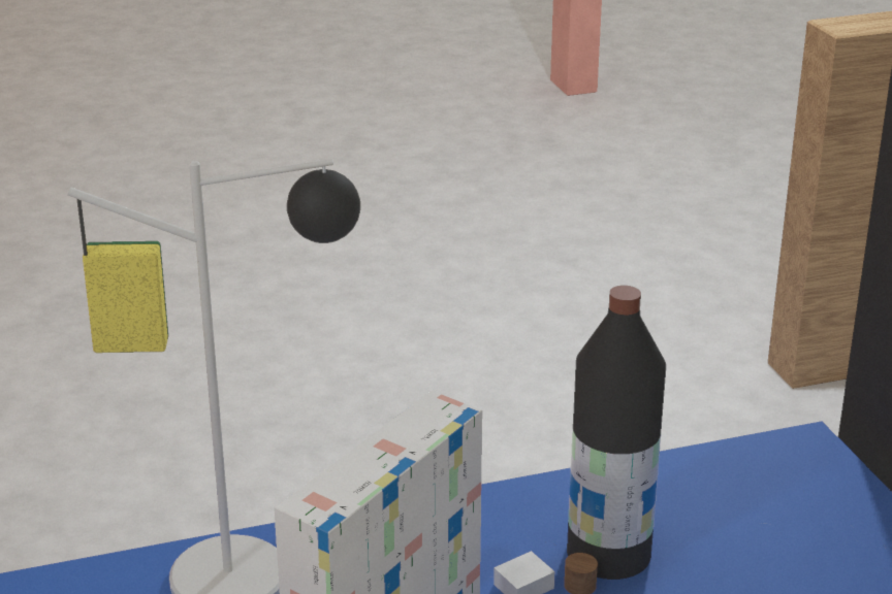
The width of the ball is 6 cm.
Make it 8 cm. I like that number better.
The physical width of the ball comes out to 6 cm.
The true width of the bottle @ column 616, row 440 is 9 cm.
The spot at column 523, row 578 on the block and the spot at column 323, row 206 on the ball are 46 cm apart.
